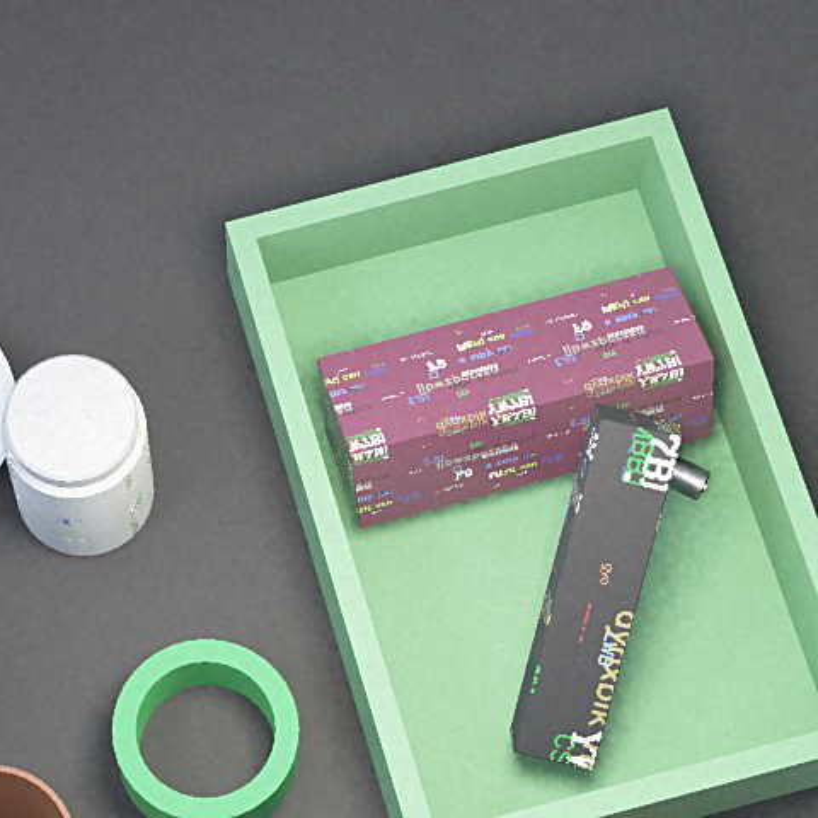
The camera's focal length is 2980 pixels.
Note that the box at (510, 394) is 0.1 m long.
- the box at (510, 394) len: 0.1 m
